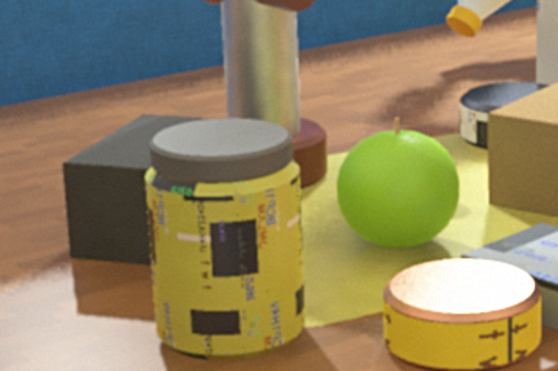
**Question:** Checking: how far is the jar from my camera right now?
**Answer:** approx. 85 cm

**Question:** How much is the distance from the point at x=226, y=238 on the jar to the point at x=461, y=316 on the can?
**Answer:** approx. 12.8 cm

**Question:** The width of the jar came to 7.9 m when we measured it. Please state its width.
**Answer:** That 7.9 m doesn't fit this picture. I'd estimate 7.9 cm.

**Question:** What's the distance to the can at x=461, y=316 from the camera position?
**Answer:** approx. 84.8 cm

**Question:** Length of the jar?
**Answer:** approx. 13.1 cm

